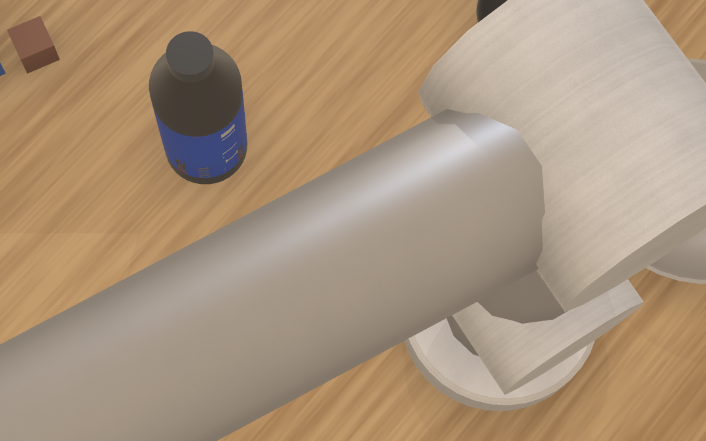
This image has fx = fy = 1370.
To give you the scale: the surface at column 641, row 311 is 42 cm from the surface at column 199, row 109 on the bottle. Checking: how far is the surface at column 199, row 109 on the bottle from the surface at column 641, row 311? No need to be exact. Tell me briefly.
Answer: 42 cm
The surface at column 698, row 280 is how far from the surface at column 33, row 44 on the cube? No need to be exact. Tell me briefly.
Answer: Straight line: 60 cm.
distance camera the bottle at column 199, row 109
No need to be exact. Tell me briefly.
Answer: Depth: 105 cm.
